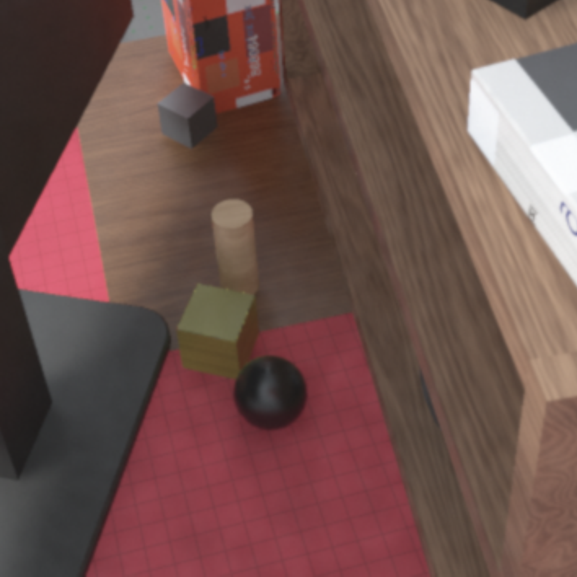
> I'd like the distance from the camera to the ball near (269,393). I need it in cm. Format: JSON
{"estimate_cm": 68.7}
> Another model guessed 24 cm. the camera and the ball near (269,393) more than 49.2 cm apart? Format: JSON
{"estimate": true}
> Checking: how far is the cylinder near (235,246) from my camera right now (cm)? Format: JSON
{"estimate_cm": 75.5}
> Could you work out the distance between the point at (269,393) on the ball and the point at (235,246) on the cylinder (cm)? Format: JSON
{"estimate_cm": 10.6}
